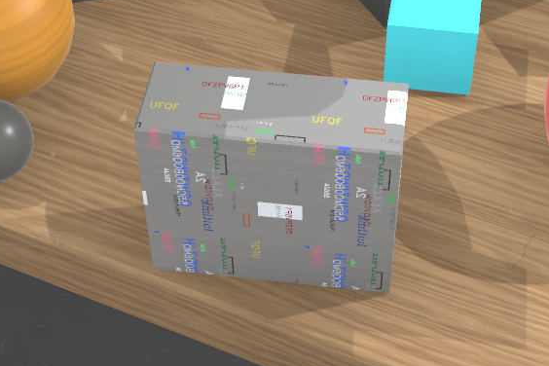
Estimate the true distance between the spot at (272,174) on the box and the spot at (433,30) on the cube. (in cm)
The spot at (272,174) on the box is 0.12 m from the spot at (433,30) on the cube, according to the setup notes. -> 12 centimeters
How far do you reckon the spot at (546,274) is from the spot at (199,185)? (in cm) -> Approx. 13.4 centimeters
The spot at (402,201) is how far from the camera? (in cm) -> Approx. 47.5 centimeters
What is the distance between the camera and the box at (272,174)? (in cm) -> Approx. 40.6 centimeters
